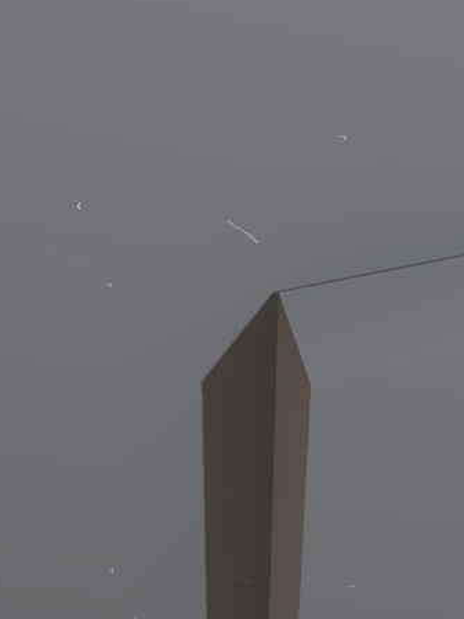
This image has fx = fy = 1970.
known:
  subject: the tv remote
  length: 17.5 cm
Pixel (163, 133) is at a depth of 37 cm.
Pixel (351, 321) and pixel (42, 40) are 9.9 cm apart.
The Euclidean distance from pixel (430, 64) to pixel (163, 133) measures 5.2 cm.
